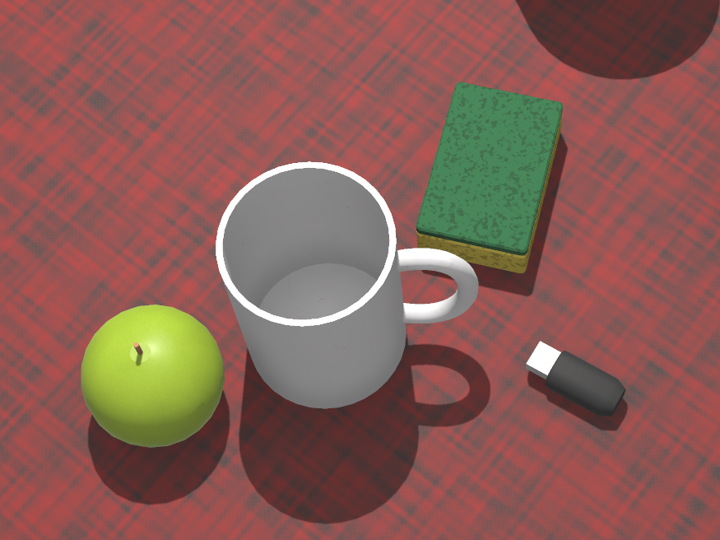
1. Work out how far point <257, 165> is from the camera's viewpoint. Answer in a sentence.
Point <257, 165> sits about 849 millimeters away.
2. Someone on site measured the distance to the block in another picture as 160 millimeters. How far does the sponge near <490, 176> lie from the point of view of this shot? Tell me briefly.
Depth: 804 millimeters.
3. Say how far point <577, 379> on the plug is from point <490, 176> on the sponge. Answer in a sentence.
I'd say 114 millimeters.
